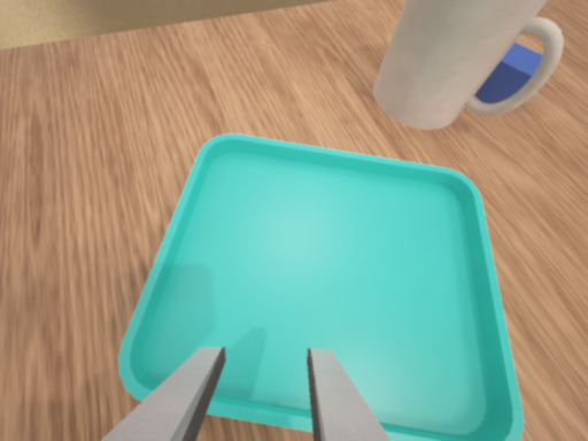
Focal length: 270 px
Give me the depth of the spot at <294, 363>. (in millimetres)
162 mm
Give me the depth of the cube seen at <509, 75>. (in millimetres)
255 mm
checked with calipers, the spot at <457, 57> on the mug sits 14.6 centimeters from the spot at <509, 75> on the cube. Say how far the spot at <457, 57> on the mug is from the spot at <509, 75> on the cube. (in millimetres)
146 mm
